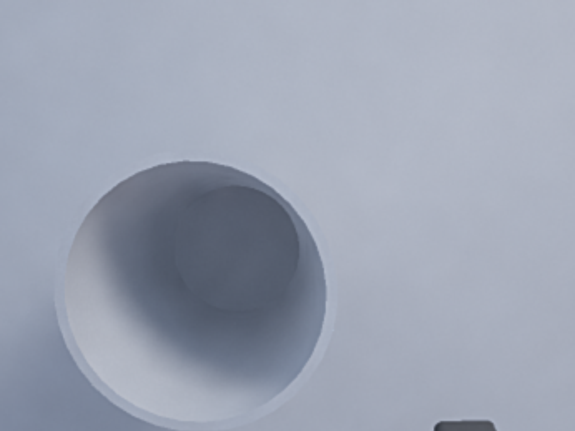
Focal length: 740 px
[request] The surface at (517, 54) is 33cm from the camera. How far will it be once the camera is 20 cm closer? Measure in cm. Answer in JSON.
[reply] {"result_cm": 13}
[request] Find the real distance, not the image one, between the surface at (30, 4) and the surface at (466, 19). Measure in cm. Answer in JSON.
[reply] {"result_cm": 19.8}
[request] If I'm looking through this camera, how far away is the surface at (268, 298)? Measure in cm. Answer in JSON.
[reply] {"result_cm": 34.4}
